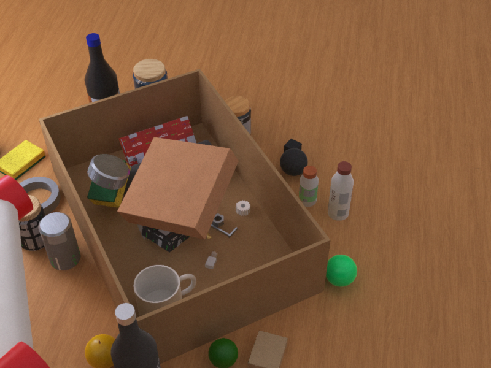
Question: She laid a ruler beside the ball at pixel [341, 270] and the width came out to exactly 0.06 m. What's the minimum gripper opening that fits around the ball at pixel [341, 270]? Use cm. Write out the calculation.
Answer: Physical size = 6.0 cm (given)
No estimate is needed, so the answer is 6.0 cm.
